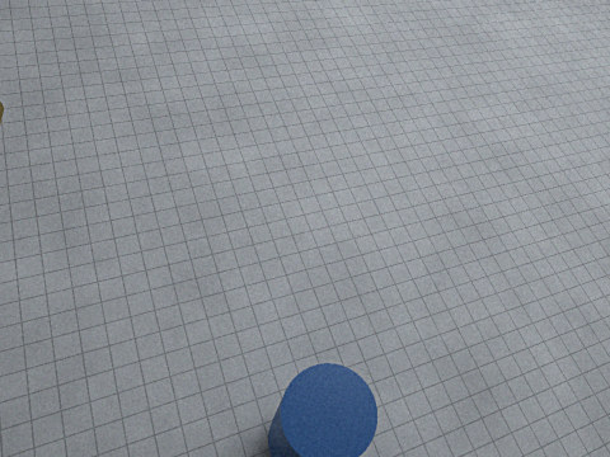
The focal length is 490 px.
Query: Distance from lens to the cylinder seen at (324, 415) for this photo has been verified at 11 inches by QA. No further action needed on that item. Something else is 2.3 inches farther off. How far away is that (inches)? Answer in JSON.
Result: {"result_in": 13.3}
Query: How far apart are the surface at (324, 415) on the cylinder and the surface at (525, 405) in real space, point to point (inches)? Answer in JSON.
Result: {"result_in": 8.1}
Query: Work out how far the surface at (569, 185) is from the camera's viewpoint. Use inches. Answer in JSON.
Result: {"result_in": 20.7}
